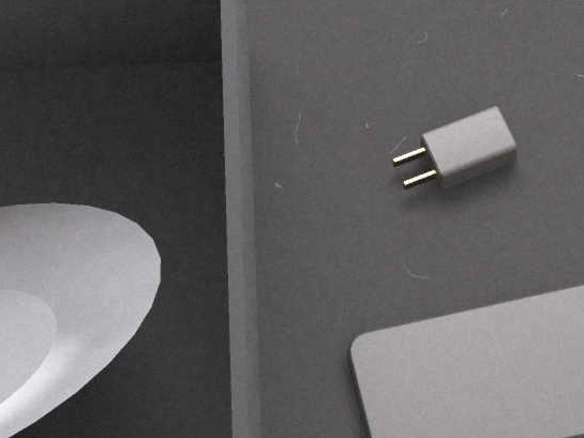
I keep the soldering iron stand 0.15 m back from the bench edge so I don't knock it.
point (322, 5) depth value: 1.6 m
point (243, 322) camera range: 1.3 m
